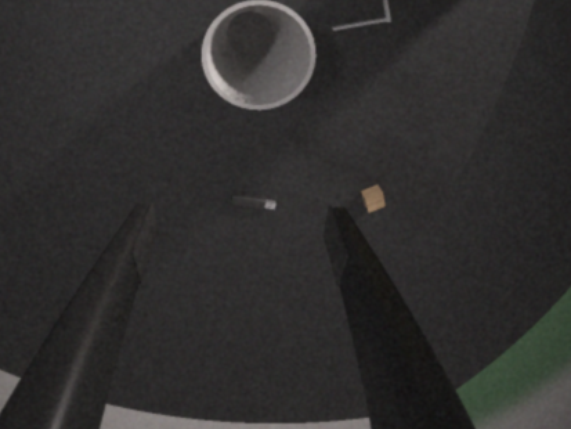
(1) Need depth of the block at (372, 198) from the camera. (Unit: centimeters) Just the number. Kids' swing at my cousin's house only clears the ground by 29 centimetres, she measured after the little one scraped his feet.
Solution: 37.5
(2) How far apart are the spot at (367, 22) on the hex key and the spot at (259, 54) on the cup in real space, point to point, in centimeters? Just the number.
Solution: 10.6
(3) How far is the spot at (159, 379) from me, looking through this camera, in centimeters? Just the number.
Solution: 66.4
